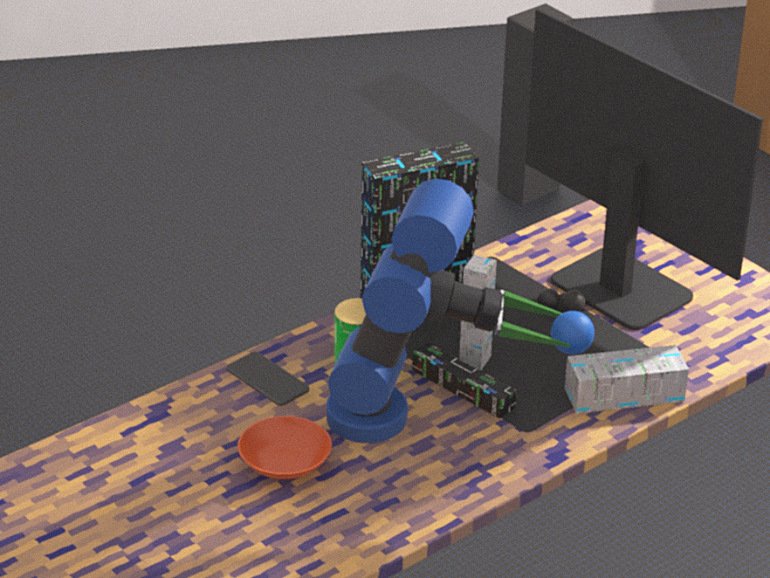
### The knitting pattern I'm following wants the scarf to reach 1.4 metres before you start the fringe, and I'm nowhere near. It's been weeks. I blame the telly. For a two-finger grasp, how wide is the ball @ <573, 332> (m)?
Close to 0.06 metres.

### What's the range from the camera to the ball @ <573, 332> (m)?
Estimated at 3.18 metres.

